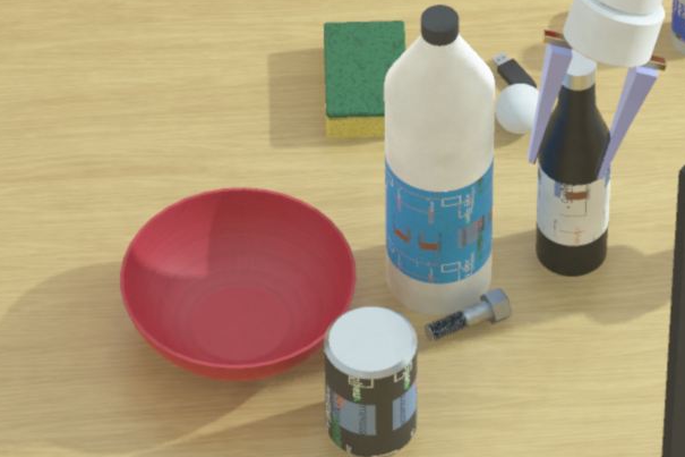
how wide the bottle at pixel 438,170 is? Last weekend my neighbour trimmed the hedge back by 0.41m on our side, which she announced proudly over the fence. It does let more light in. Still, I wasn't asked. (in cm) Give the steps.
Depth ≈ 386.2 cm
Opposite edges: (385, 159), (493, 159)
Apparent size = 493 − 385 = 108 px
Focal length ≈ 4800 px
Real size = depth × apparent size ÷ focal length = 386.2 × 108 ÷ 4800 = 8.7 cm
